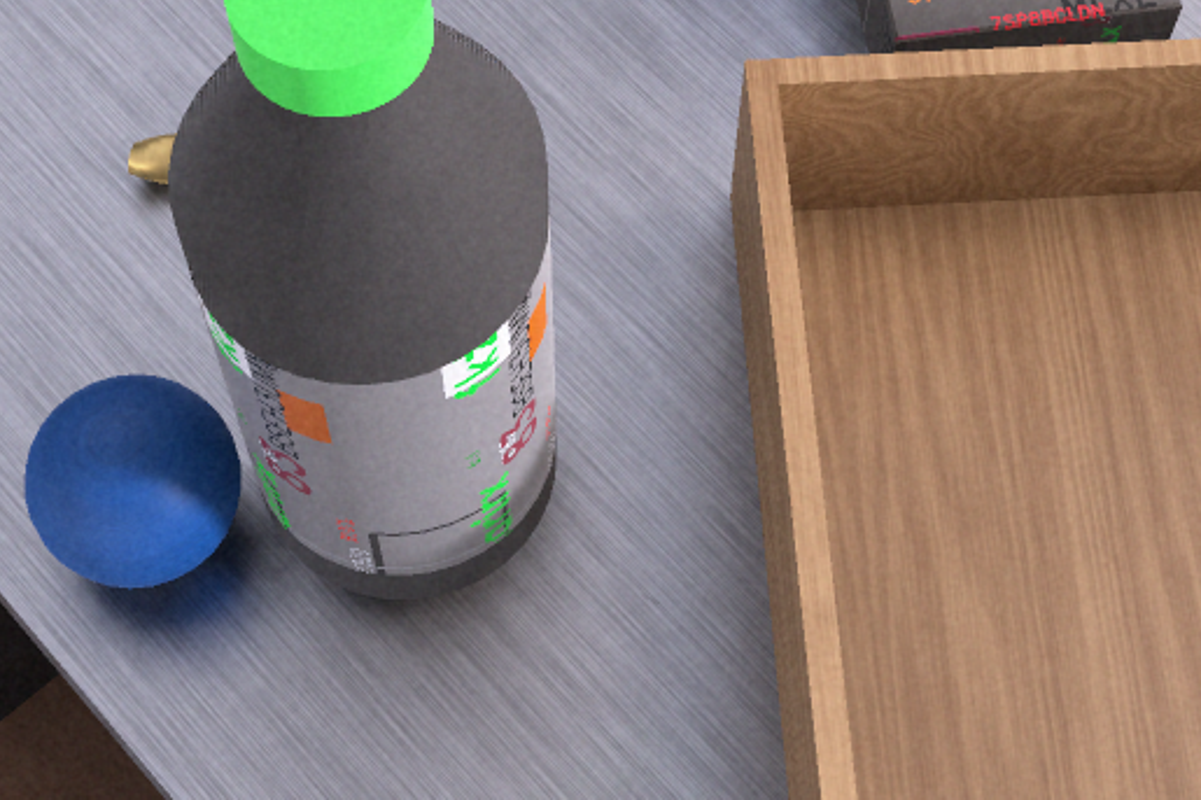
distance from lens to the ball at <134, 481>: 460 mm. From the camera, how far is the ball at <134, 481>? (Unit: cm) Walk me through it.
Distance from the camera = 46.0 cm, as given
So the depth is 46.0 cm.
